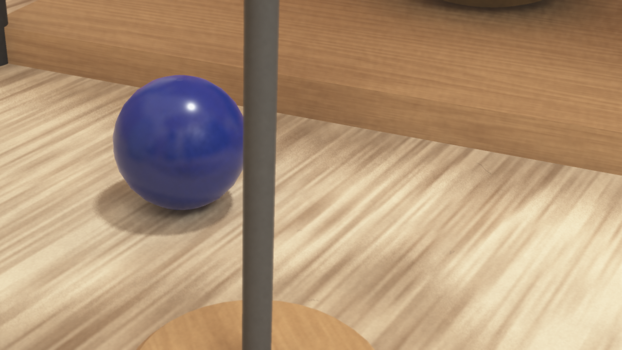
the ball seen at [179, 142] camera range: 26.4 cm
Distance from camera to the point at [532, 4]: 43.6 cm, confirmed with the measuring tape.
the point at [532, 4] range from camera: 43.6 cm
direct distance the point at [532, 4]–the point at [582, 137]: 13.4 cm
